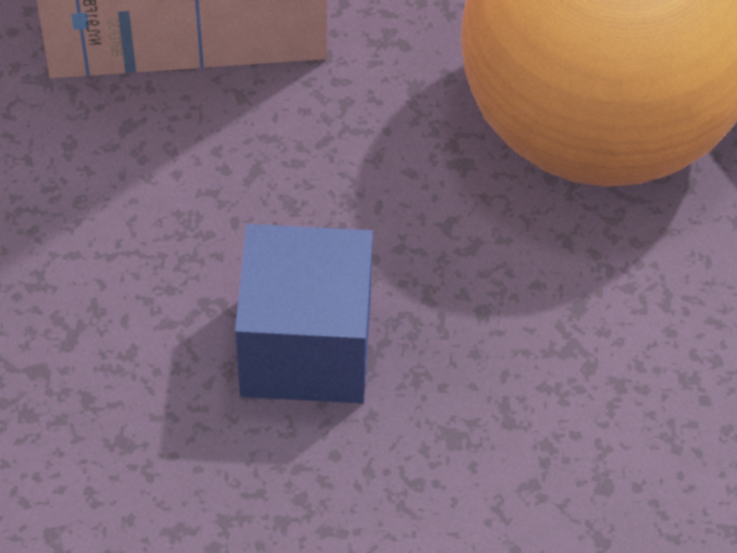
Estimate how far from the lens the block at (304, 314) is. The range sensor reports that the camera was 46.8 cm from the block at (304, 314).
46.8 cm
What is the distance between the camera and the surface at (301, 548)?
46.8 cm
